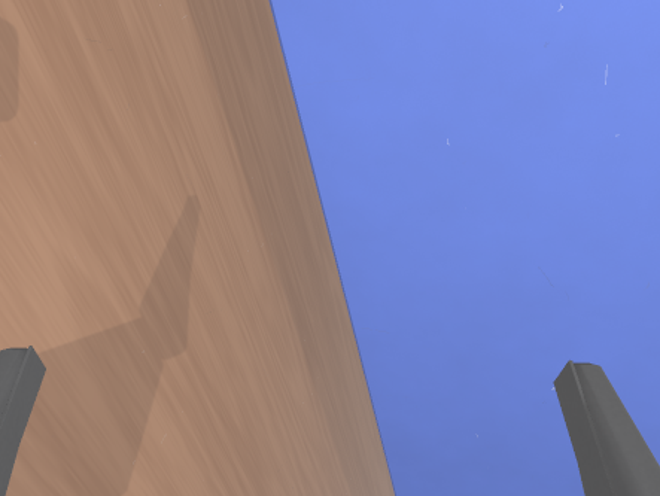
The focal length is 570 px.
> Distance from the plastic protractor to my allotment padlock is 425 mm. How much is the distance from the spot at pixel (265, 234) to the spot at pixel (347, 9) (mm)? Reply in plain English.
Measured point to point, the spot at pixel (265, 234) and the spot at pixel (347, 9) are 271 mm apart.
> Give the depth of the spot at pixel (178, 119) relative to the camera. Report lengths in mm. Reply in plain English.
Measured from the camera, the spot at pixel (178, 119) is 370 mm away.
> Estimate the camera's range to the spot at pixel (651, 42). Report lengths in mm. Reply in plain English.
The z-distance from the camera to the spot at pixel (651, 42) is 238 mm.
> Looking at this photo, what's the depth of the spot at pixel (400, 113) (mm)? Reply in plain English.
The distance between the lens and the spot at pixel (400, 113) is 280 mm.
